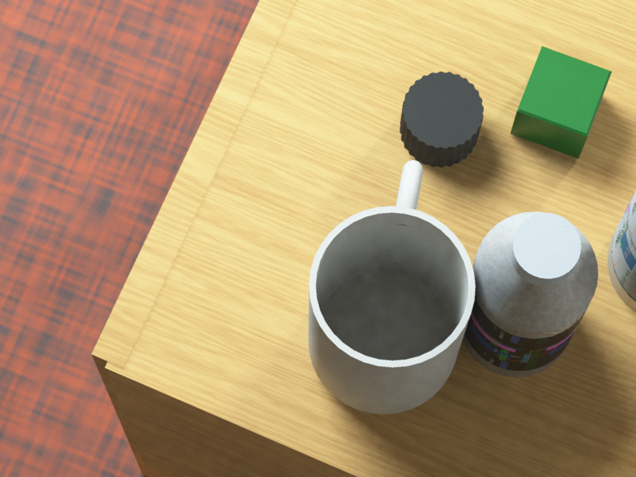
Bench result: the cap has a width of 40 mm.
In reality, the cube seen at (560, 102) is 37 mm wide.
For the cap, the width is 40 mm.
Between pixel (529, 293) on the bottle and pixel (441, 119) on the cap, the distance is 146 mm.
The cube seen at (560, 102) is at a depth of 1067 mm.
